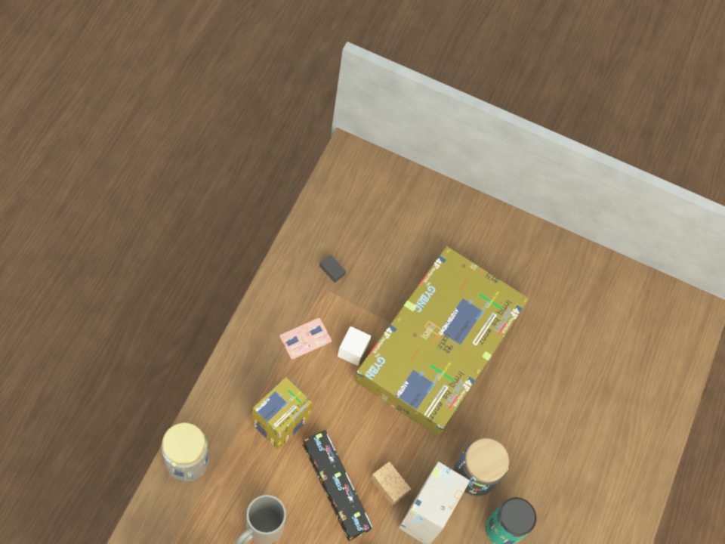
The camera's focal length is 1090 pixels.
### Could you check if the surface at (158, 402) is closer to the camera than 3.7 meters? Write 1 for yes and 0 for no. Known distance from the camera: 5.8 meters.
0

